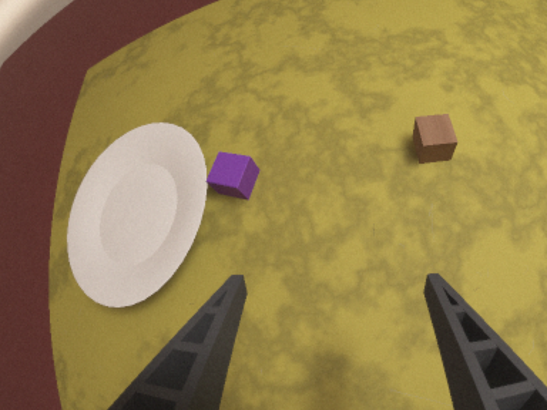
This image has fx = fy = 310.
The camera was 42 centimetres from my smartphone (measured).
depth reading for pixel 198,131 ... 31 centimetres
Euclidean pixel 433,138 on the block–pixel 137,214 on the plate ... 27 centimetres
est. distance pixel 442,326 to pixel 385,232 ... 14 centimetres
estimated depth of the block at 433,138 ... 20 centimetres
